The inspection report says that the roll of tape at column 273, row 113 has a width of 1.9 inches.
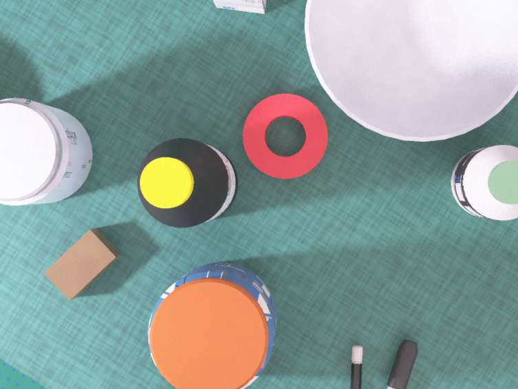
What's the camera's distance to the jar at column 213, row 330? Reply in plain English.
The distance between the lens and the jar at column 213, row 330 is 22.9 inches.

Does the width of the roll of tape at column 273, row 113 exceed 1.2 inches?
yep

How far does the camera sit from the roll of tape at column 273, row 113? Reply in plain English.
Measured from the camera, the roll of tape at column 273, row 113 is 26 inches away.

